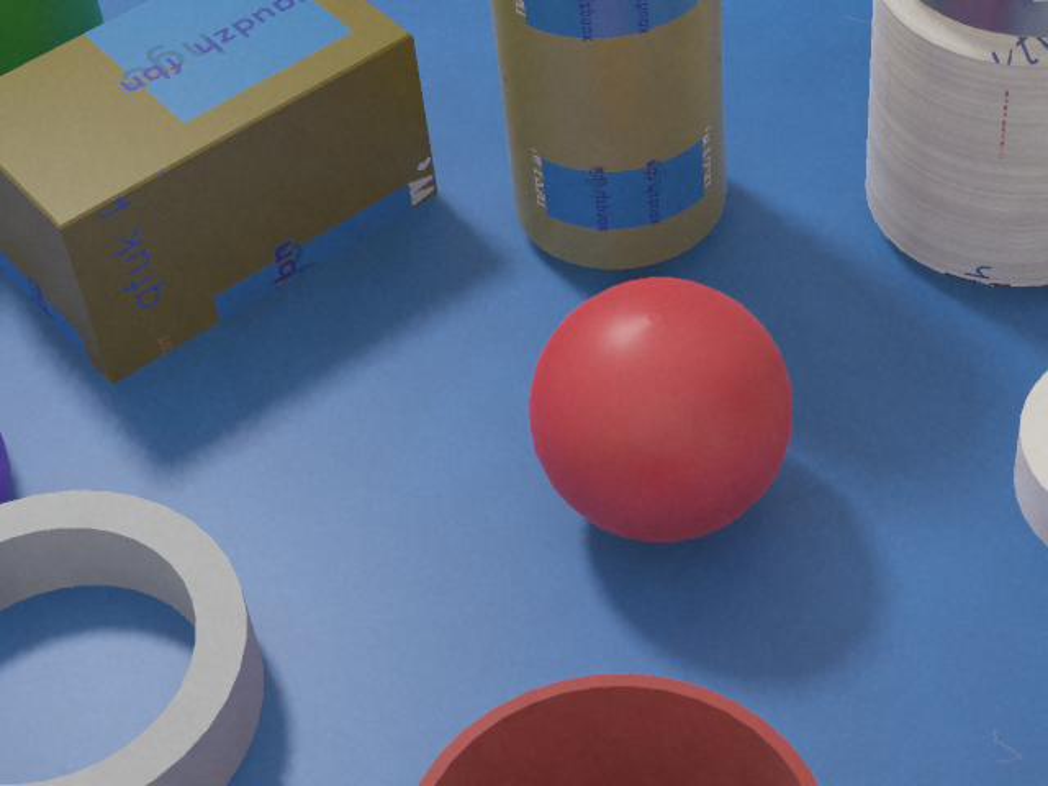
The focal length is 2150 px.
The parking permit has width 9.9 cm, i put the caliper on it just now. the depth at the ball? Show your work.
Real span ≈ 6.5 cm
Opposite edges: (529, 410), (791, 410)
Span in pixels = 791 − 529 = 262 px
Depth = focal length × real span ÷ span in pixels = 2150 × 6.5 ÷ 262 = 53.3 cm
